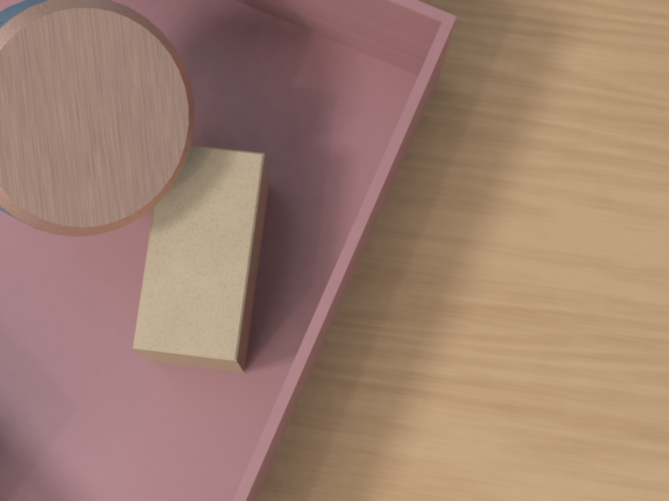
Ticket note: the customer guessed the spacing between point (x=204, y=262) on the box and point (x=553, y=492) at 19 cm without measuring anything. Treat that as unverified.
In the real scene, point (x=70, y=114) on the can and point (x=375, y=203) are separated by 11 cm, point to point.
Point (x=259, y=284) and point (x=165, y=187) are 8 cm apart.
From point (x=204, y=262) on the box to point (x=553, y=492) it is 17 cm.
